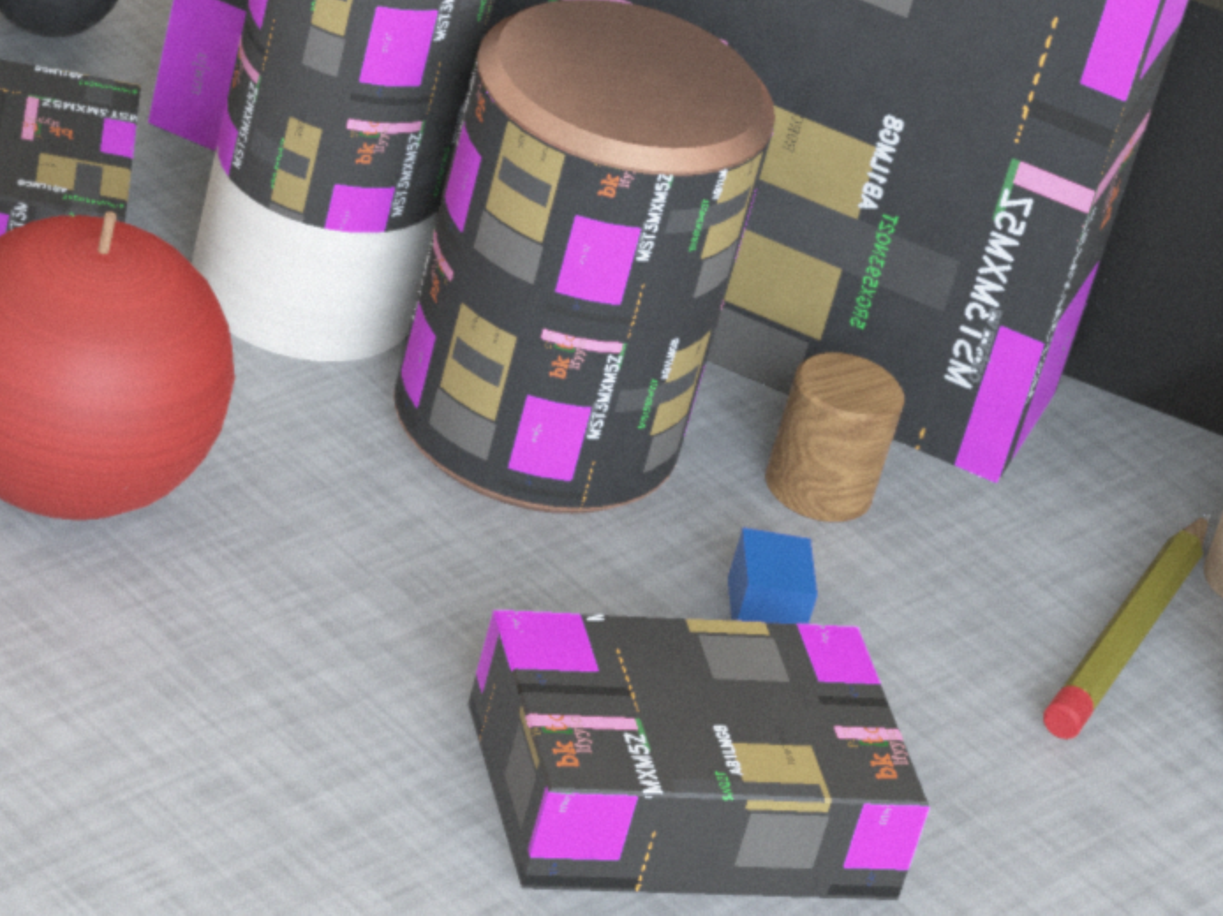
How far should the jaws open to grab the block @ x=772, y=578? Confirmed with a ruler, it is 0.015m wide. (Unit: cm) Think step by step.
Actual size ≈ 1.5 cm (given)
No estimate is needed, so the answer is 1.5 cm.
